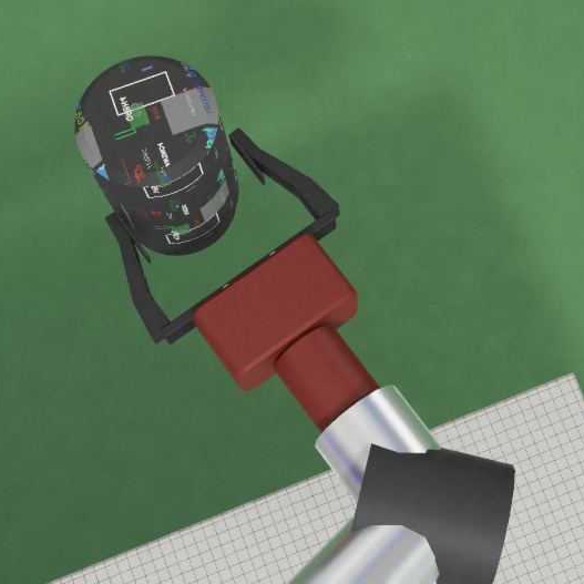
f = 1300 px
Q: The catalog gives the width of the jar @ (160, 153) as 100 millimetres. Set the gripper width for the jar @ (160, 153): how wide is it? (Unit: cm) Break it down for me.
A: Real span = 10.0 cm (your figure)
Answer: 10.0 cm
